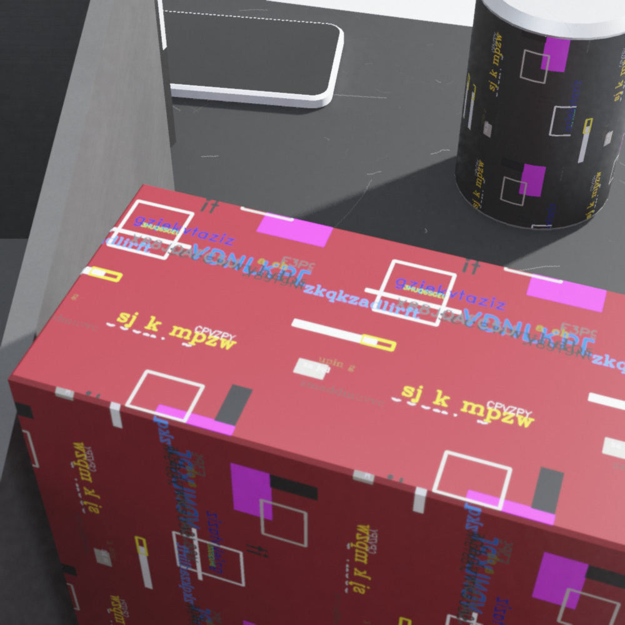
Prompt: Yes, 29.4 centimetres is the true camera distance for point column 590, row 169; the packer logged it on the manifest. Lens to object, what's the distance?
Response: 29.4 centimetres.

